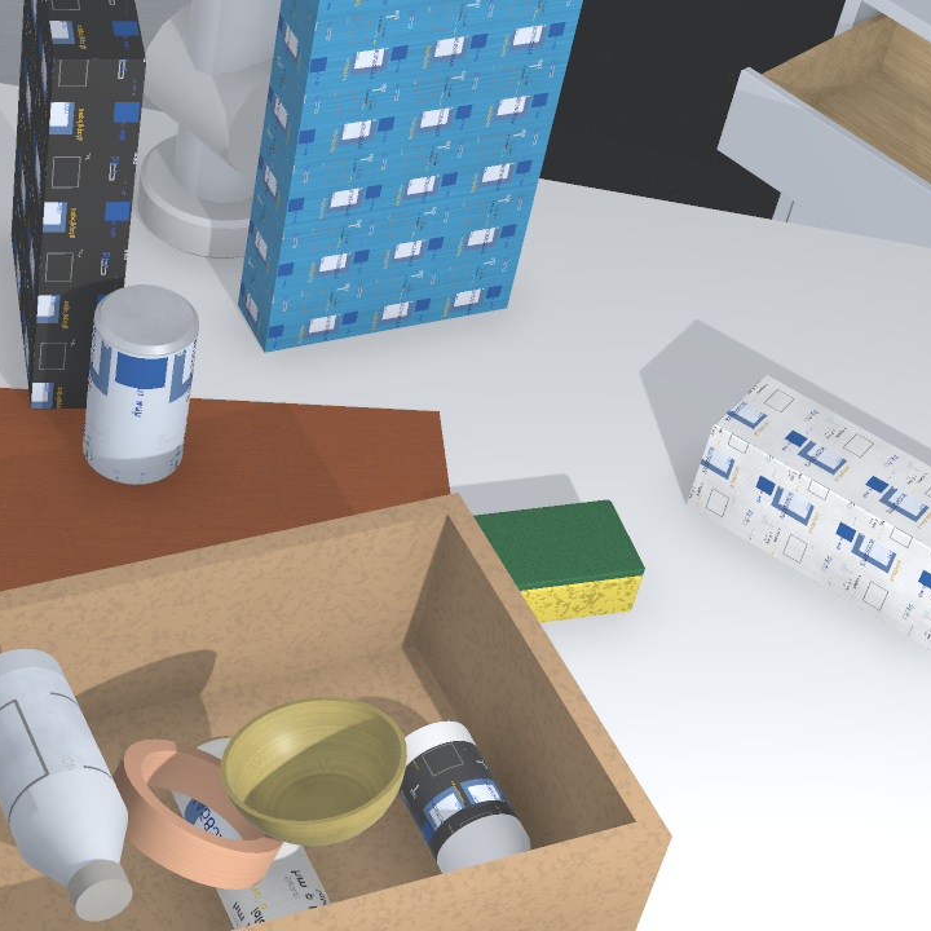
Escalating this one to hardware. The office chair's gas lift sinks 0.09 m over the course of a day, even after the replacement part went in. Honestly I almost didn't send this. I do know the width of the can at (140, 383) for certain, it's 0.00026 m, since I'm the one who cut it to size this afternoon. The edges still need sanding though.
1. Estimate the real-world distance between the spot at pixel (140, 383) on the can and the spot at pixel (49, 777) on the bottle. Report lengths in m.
0.36 m
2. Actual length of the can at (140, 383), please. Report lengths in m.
0.13 m
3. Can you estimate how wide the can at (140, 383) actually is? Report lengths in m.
Roughly 0.06 m. The 0.00026 m figure must have the wrong number or unit.
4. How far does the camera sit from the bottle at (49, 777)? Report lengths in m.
1.23 m
